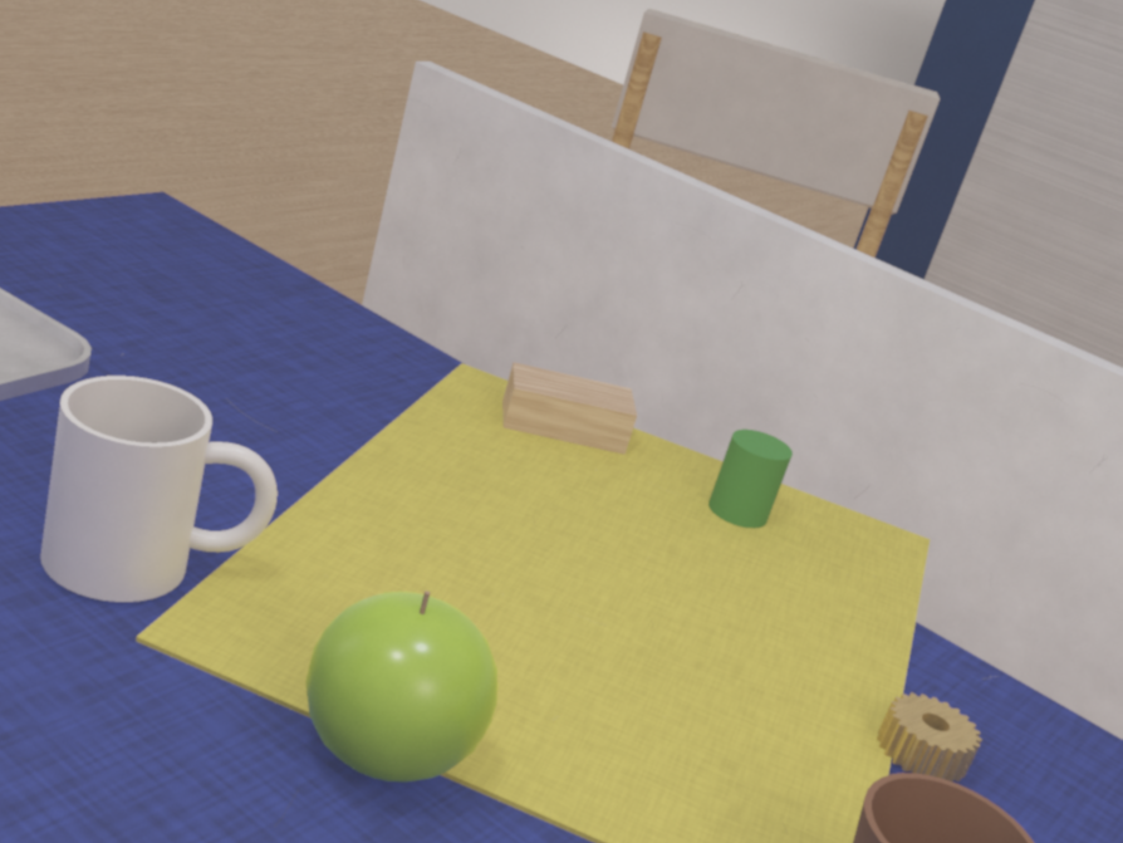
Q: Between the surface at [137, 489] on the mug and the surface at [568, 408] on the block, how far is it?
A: 364 mm
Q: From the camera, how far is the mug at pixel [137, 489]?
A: 667 mm
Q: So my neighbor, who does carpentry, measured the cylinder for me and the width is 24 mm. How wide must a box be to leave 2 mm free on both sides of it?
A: 28 mm
